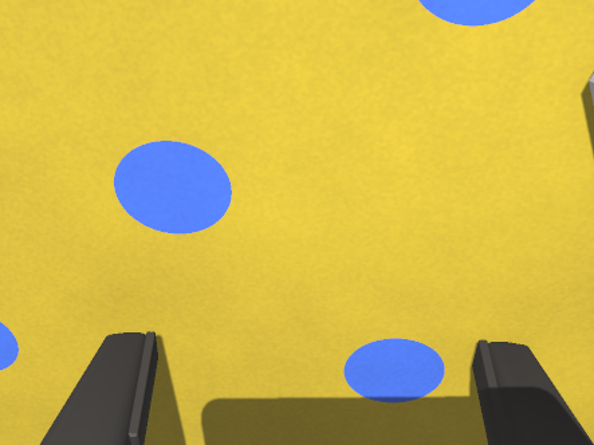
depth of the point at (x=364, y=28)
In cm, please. Around 10.3 centimetres
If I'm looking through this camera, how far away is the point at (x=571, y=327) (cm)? Around 13.6 centimetres
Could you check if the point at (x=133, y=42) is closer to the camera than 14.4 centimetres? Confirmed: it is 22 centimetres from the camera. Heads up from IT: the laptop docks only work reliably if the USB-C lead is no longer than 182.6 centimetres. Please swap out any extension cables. No
